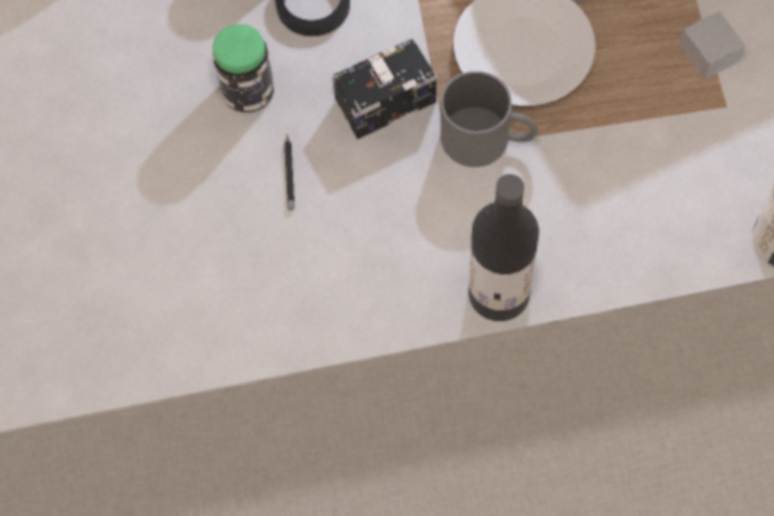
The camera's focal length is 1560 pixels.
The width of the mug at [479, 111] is 0.11 metres.
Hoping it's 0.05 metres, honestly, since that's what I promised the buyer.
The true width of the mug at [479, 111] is 0.11 metres.
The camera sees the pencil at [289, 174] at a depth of 1.96 metres.
